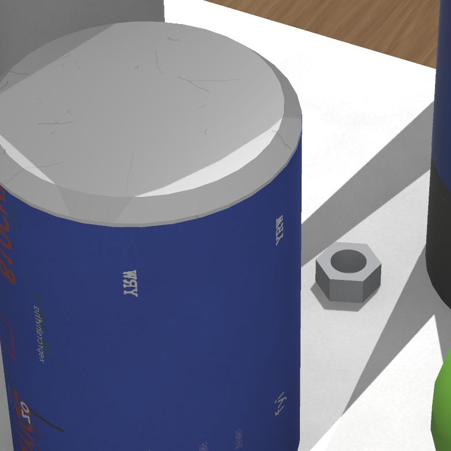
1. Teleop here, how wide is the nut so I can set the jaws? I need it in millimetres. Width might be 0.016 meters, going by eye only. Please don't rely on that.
About 18 mm.
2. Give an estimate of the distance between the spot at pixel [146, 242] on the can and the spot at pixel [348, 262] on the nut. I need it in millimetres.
Just about 150 mm.
